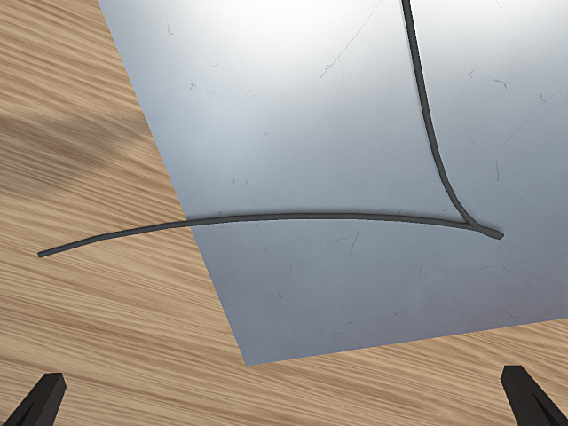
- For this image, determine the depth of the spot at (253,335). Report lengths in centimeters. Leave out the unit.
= 40.8
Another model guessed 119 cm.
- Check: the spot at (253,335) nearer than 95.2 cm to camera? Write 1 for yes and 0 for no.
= 1
